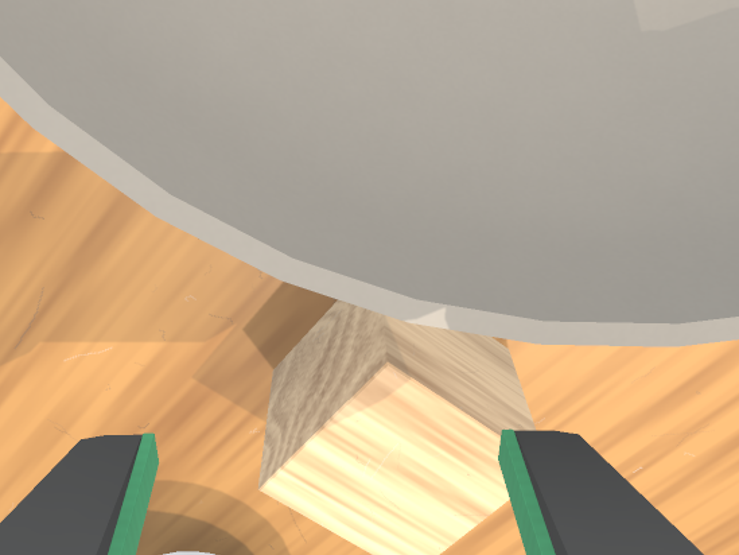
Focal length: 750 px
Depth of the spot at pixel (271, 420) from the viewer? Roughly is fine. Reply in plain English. It's about 0.15 metres away.
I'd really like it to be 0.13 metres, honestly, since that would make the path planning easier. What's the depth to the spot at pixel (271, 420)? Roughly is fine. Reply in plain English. It's 0.15 metres away.
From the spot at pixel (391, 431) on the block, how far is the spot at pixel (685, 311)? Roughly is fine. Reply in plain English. Looks like 0.06 metres.
